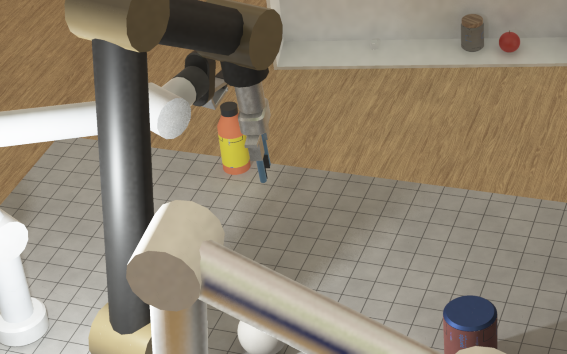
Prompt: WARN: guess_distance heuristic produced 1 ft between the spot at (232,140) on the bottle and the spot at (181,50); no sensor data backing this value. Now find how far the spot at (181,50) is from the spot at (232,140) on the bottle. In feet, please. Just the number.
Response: 6

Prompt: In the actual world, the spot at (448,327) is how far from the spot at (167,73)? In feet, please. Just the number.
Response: 8

